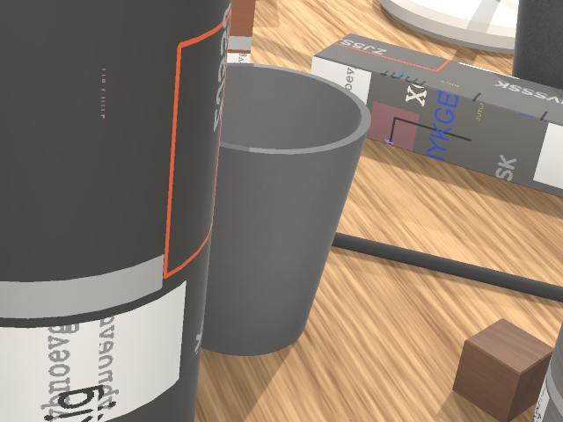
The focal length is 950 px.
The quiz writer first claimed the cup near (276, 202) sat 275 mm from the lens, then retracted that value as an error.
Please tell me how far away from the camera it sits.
Looks like 279 mm.

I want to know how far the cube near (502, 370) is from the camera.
294 mm or so.

